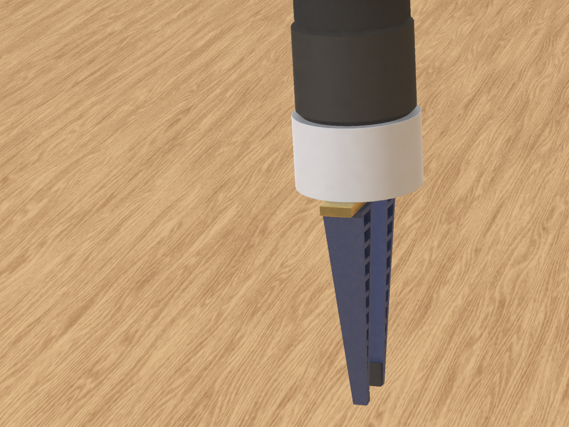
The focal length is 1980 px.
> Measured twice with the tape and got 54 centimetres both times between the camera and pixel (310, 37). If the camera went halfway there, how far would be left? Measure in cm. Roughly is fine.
27
